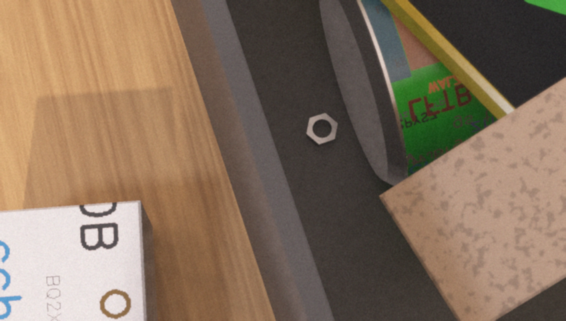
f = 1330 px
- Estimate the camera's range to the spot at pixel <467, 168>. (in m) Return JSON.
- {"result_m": 0.323}
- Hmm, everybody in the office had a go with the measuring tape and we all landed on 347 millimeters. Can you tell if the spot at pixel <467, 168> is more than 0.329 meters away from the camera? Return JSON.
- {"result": true}
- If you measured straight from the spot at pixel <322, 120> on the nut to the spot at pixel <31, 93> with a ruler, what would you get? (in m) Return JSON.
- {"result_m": 0.109}
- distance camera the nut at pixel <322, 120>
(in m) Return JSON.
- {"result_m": 0.483}
